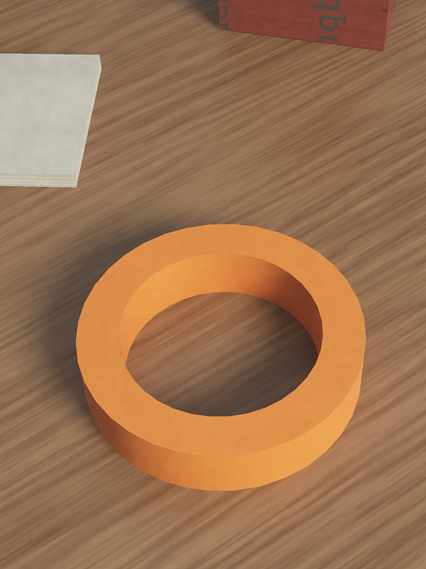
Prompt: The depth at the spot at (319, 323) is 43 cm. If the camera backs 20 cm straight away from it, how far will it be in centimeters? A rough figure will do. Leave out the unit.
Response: 63

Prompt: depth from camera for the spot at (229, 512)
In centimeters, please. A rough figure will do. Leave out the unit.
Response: 40

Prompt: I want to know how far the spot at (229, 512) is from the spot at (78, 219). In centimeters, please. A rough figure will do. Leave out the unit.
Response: 17

